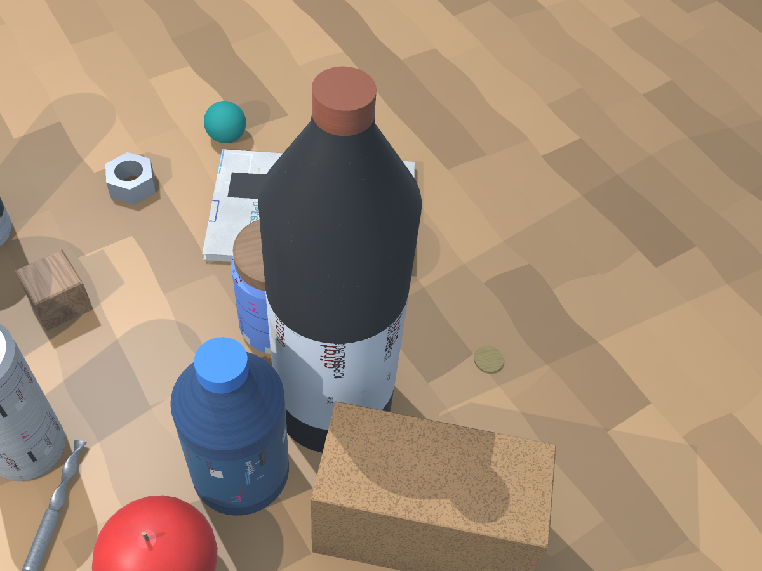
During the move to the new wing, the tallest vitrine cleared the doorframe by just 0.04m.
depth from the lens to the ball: 0.77m
